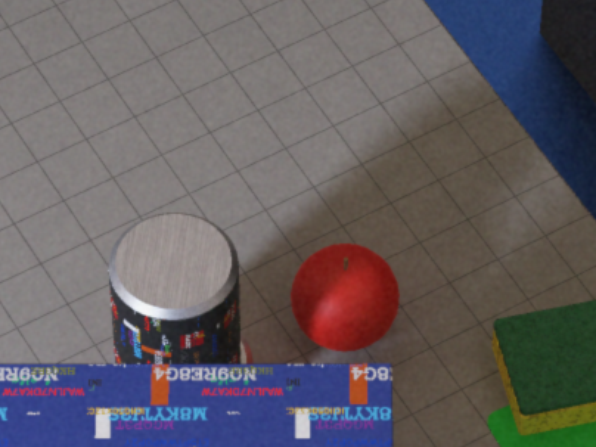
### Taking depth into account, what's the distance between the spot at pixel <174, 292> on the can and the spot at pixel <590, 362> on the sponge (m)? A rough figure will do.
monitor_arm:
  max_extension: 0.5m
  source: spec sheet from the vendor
My estimate is 0.3m.

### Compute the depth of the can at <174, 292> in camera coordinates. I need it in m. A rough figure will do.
The can at <174, 292> sits about 2.1m away.

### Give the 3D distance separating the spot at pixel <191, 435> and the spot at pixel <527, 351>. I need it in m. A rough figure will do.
Roughly 0.4m.

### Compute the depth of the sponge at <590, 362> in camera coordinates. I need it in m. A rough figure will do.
The camera is 2.2m from the sponge at <590, 362>.

